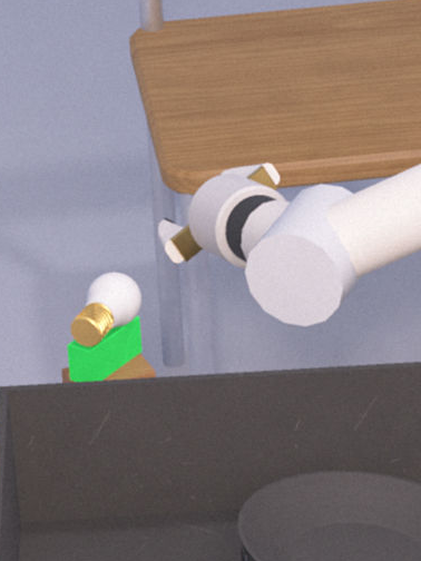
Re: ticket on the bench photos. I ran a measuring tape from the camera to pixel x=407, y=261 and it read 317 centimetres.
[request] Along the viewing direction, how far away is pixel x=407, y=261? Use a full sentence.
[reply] Relative to the camera, pixel x=407, y=261 sits at a depth of 317 centimetres.
